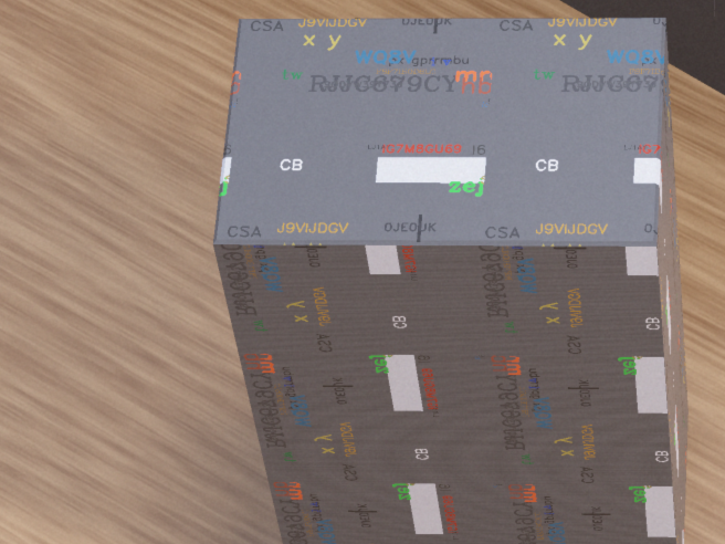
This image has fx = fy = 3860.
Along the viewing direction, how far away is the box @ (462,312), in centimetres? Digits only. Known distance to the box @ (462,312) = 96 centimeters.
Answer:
96
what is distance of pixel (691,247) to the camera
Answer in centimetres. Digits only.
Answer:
115.5
